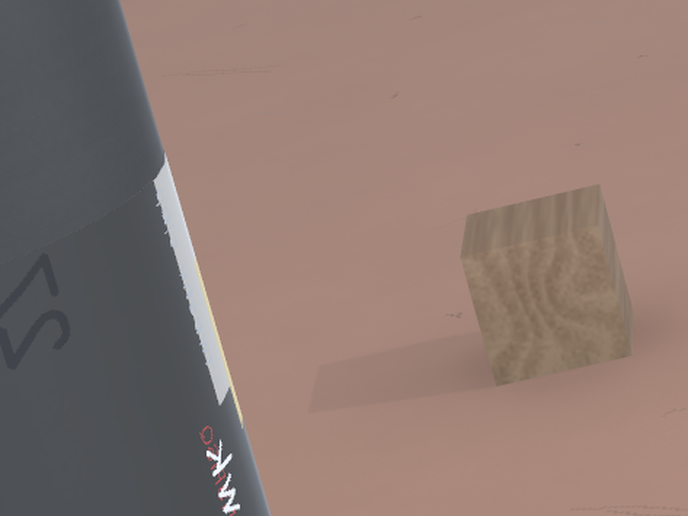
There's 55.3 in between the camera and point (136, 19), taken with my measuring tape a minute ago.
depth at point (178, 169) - 46.7 in
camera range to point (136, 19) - 55.3 in
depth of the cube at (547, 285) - 35.8 in
